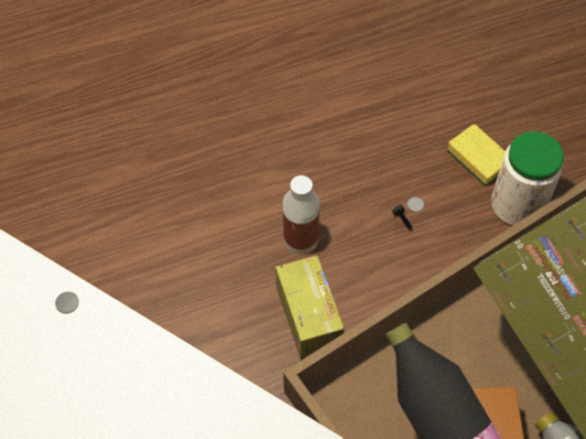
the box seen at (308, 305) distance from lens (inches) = 56
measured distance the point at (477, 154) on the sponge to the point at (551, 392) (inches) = 15.4
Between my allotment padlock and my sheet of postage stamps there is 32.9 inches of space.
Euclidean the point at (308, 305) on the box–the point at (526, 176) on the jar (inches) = 14.1
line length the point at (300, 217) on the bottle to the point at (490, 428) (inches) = 15.6
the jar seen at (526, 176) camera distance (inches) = 57
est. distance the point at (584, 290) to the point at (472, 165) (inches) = 14.7
